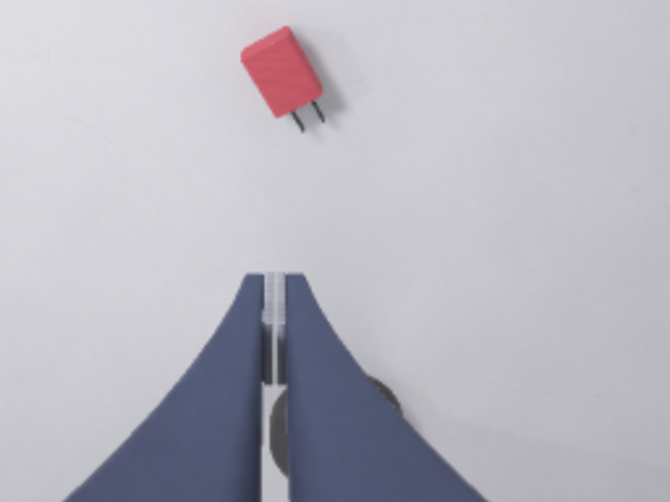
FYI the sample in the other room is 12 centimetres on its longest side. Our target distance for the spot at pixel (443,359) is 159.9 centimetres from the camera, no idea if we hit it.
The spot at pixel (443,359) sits 53.9 centimetres from the camera.
